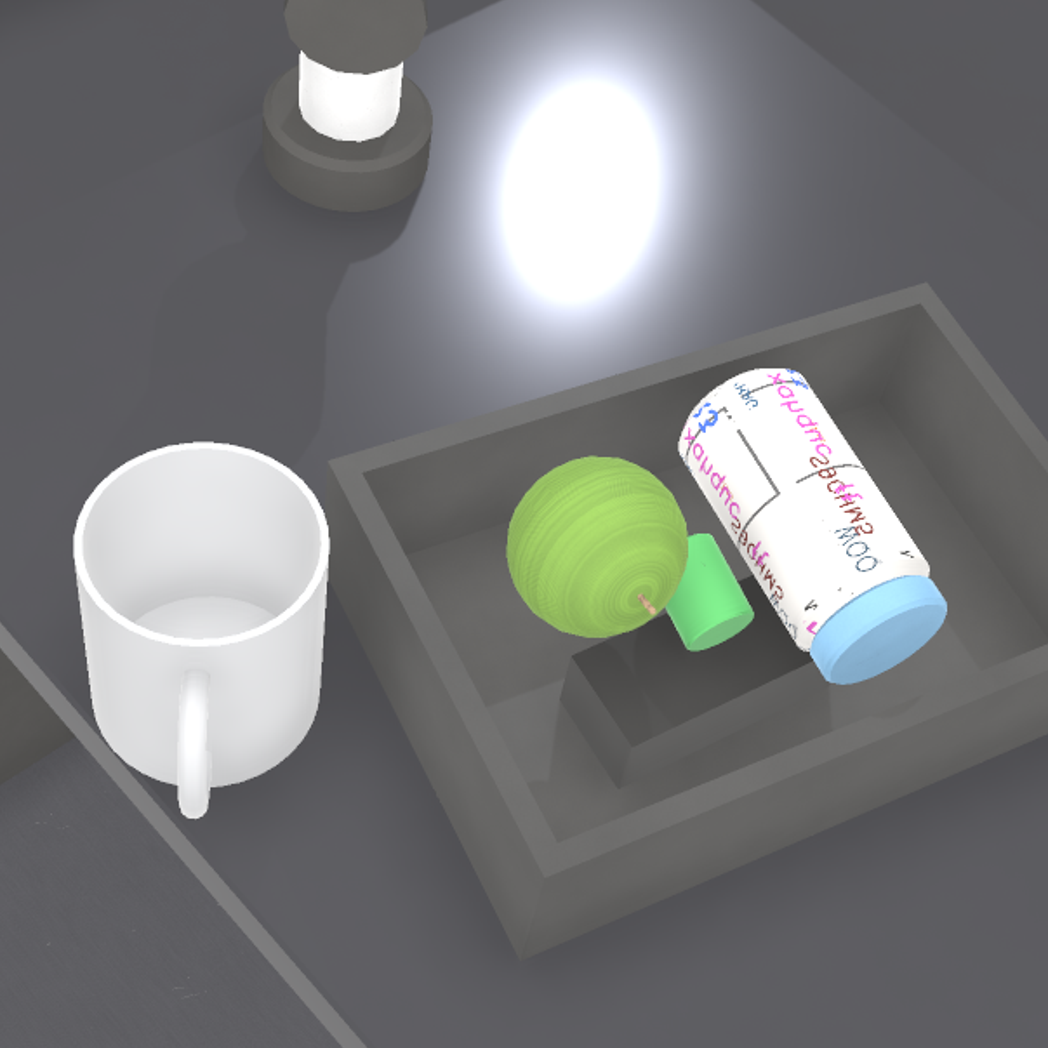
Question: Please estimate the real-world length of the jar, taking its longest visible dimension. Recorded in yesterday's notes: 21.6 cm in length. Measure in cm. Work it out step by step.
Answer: Actual span ≈ 21.6 cm (from the question)
Answer: 21.6 cm
